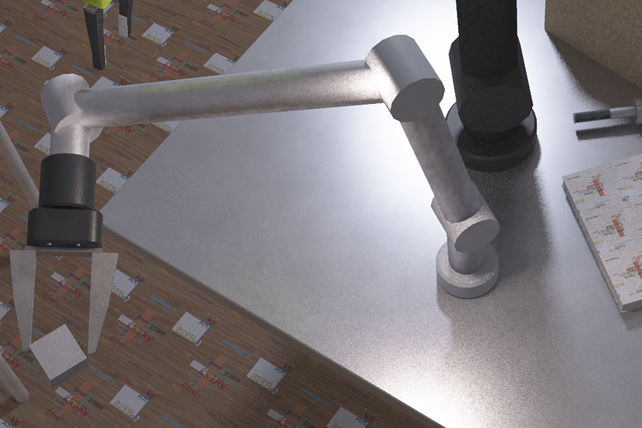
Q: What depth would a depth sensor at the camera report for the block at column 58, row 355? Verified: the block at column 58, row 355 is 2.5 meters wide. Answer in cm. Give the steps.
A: 2.5 meters can't be right, so I'll go by the picture.
True size: about 5.1 cm
Edge pixels: (39, 368), (78, 344)
Apparent size = sqrt((78 - 39)^2 + (368 - 344)^2) = 46 px
Focal length: about 1220 px
Distance = focal length * true size / apparent size = 1220 * 5.1 / 46 = 135.3 cm
